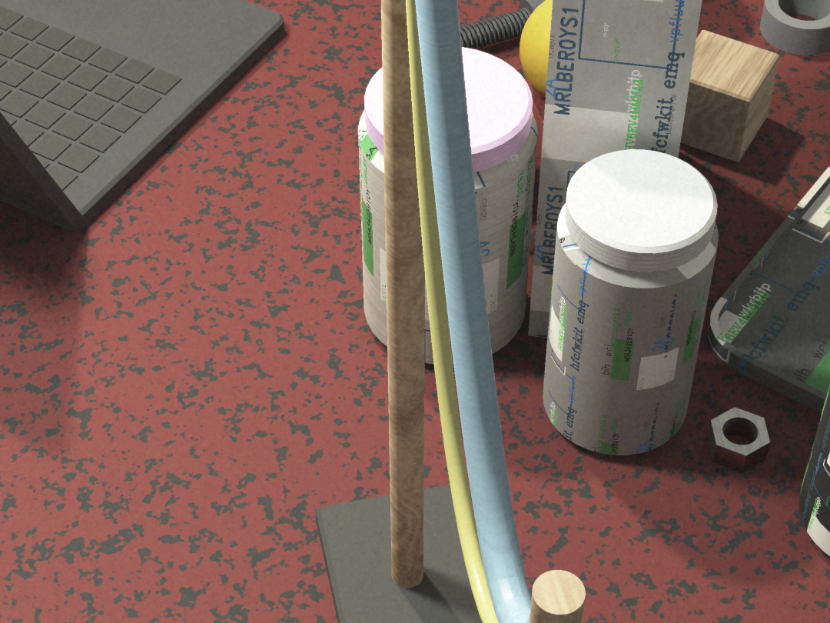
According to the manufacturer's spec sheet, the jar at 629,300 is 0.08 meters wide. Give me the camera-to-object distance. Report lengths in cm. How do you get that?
Physical size = 8.0 cm, as given
Edges: (551, 293), (704, 310)
Size in pixels = sqrt((704 - 551)^2 + (310 - 293)^2) = 154 px
Focal length ≈ 1700 px
Depth = focal length * physical size / size in pixels = 1700 * 8.0 / 154 = 88.3 cm
